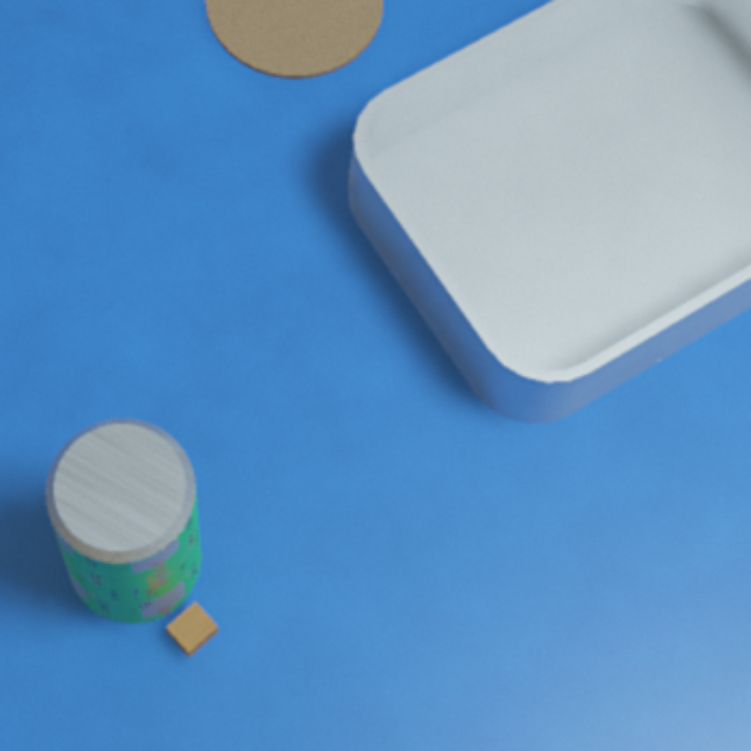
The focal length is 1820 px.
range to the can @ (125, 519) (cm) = 79
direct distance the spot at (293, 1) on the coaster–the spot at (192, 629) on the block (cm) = 36.7
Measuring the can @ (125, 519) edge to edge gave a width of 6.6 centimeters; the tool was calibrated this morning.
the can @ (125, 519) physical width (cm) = 6.6
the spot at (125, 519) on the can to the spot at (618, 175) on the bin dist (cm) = 38.4
